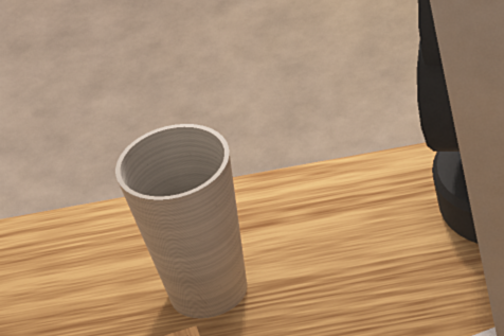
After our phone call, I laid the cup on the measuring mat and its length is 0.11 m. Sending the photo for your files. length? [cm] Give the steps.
Actual span ~ 11.0 cm (your figure)
No estimate is needed, so the answer is 11.0 cm.
